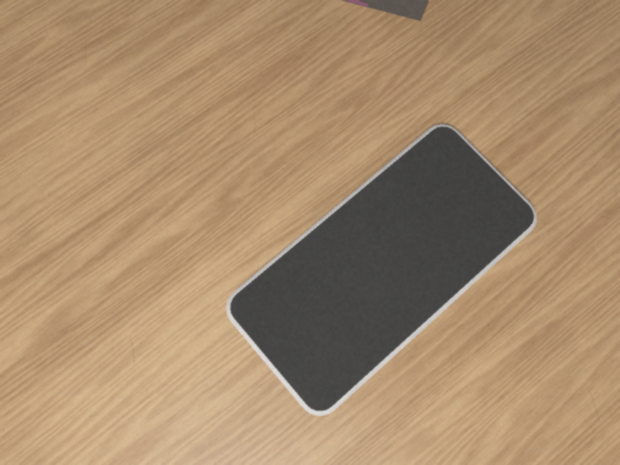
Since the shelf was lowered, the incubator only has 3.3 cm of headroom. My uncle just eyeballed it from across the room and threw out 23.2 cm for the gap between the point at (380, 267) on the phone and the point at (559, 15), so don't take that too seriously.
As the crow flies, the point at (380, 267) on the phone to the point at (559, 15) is 19 cm.
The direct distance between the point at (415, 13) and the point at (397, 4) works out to 1.1 cm.
